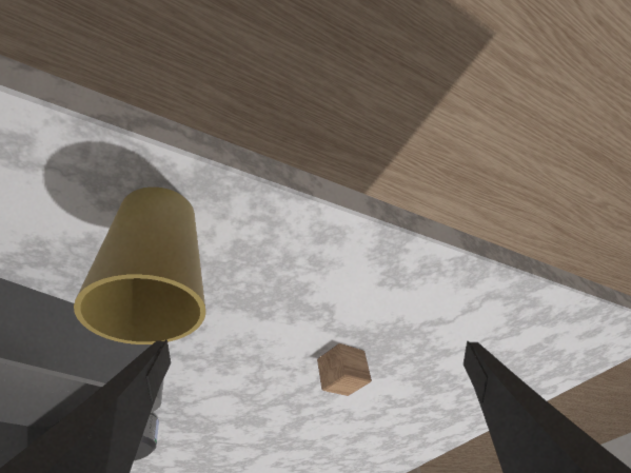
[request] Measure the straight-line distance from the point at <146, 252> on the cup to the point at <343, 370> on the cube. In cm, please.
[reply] 26.1cm.
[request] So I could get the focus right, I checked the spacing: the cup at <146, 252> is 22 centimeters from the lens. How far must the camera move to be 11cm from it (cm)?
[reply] 11cm.
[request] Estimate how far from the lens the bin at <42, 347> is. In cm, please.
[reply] 30.1cm.
